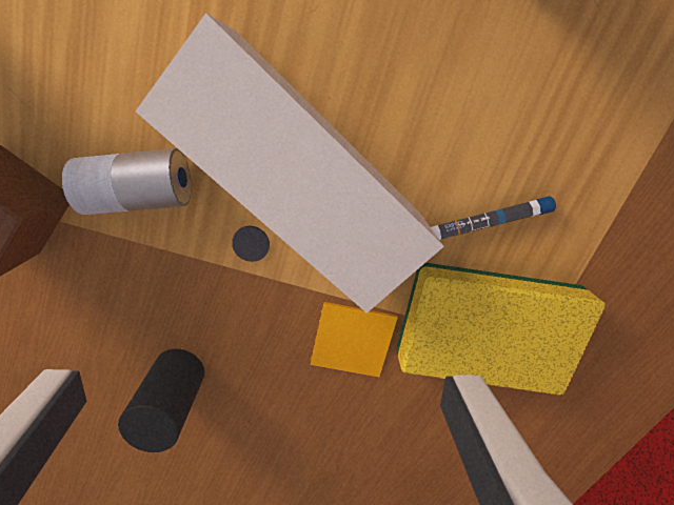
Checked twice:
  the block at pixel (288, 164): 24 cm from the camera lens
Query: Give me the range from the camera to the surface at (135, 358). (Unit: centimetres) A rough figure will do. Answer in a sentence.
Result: The range from the camera to the surface at (135, 358) is 38 cm.
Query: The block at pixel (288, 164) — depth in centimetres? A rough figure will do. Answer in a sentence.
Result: The block at pixel (288, 164) is at a depth of 24 cm.
